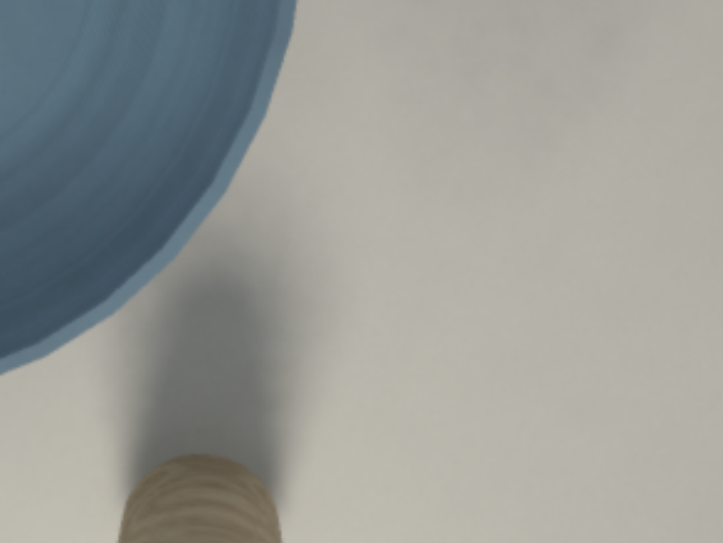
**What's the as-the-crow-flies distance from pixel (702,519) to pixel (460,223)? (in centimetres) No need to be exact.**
10

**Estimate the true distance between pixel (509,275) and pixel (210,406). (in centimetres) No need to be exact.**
7

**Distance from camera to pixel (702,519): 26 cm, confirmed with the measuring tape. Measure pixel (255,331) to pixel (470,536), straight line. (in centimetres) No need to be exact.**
7

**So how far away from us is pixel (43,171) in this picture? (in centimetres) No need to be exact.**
21

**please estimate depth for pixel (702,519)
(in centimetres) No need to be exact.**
26

